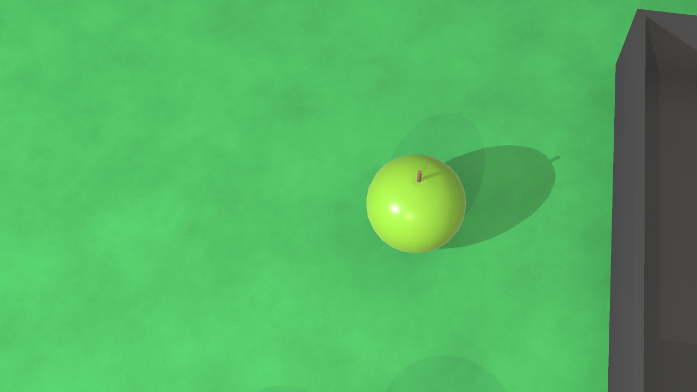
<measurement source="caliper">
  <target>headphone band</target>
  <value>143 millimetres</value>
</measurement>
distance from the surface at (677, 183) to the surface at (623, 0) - 160 millimetres
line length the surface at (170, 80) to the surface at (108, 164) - 78 millimetres
